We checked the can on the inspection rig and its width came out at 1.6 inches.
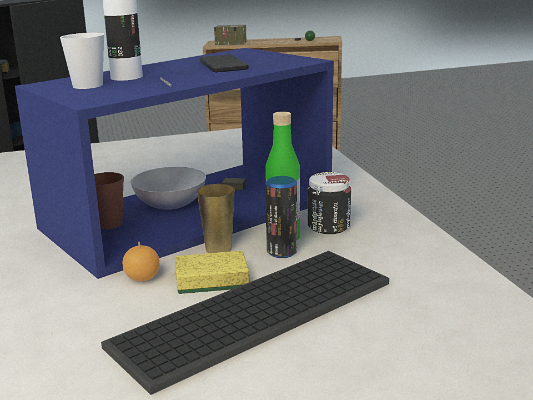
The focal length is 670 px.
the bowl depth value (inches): 44.9
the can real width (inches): 1.6
